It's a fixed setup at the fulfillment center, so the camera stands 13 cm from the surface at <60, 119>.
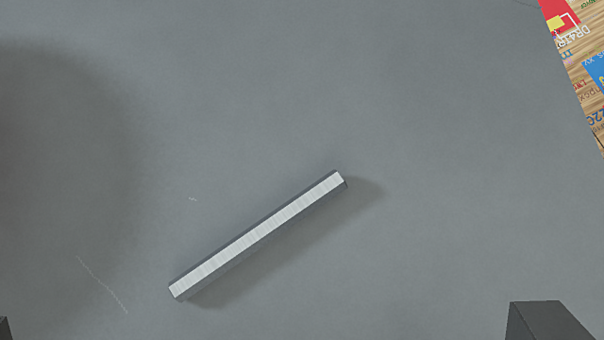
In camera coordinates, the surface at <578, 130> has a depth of 12 cm.
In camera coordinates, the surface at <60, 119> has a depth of 13 cm.
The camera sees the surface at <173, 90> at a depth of 13 cm.
